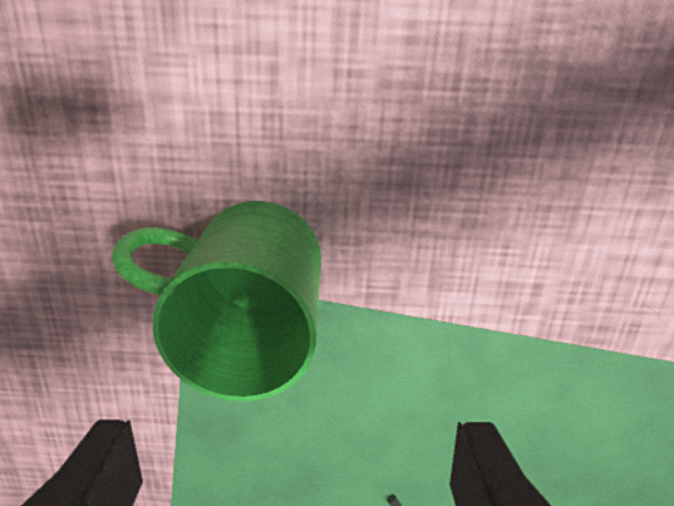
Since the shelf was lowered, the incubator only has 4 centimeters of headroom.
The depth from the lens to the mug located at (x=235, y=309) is 32 centimeters.
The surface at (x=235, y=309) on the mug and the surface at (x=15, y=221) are 16 centimeters apart.
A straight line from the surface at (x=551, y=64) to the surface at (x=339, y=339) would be 22 centimeters long.
